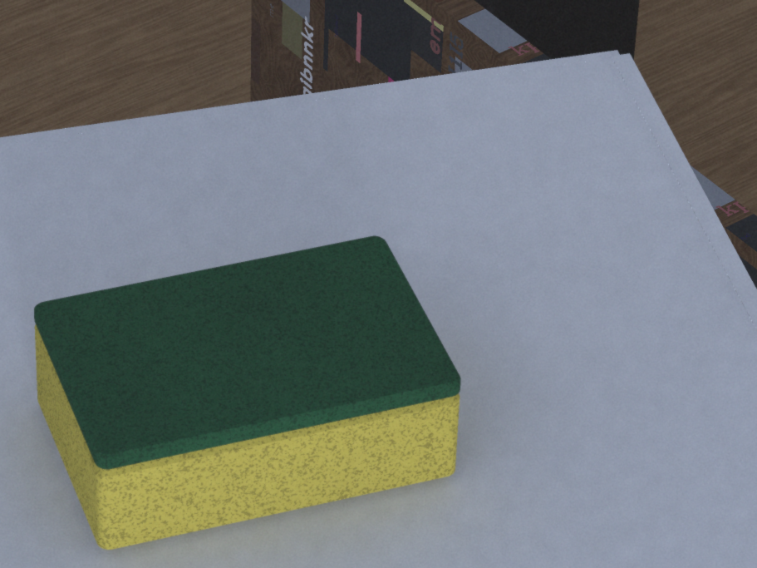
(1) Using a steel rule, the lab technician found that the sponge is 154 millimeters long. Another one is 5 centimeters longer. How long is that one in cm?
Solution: 20.4 centimeters.
